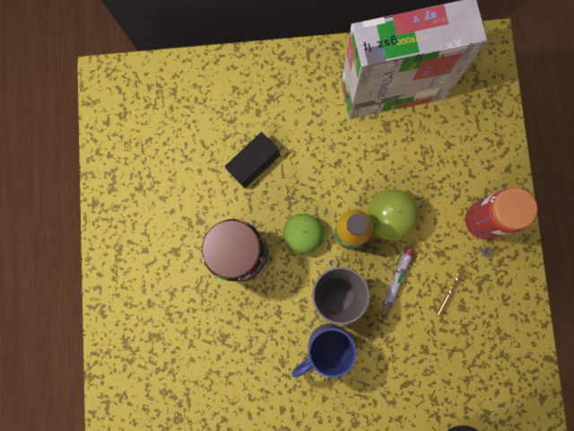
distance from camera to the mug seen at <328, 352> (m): 0.855
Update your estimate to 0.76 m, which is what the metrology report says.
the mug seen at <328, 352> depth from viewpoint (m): 0.76
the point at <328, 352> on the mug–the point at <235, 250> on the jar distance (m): 0.223
